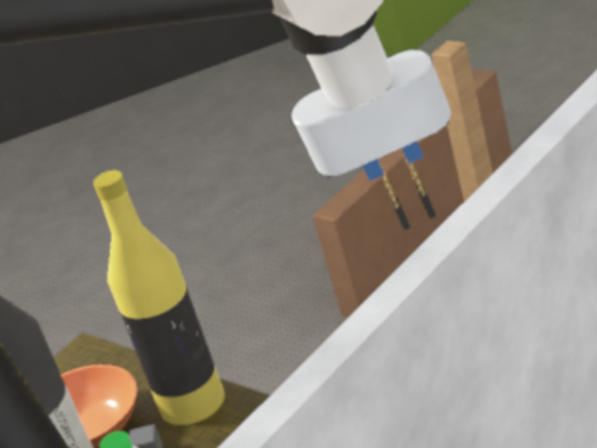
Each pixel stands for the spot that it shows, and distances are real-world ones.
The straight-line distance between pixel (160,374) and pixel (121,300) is 0.1 m.
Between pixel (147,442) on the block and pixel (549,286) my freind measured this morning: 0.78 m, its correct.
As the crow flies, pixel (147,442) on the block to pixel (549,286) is 0.78 m.
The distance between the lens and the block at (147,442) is 1.592 m.
